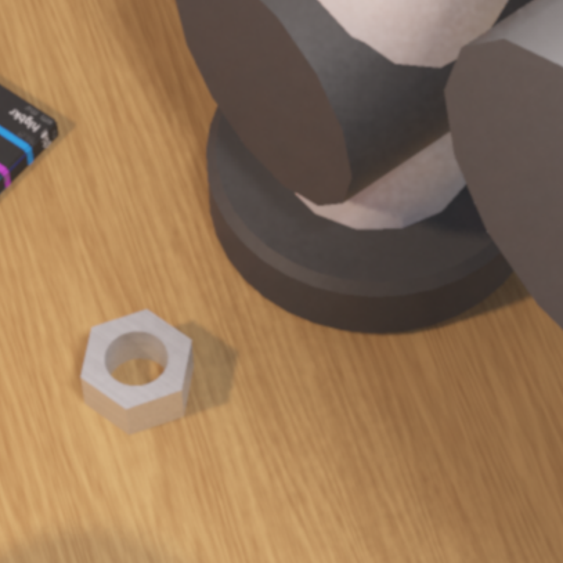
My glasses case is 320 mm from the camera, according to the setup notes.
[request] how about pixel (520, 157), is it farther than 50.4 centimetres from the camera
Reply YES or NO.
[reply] YES
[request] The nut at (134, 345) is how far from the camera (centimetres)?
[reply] 102.9 centimetres
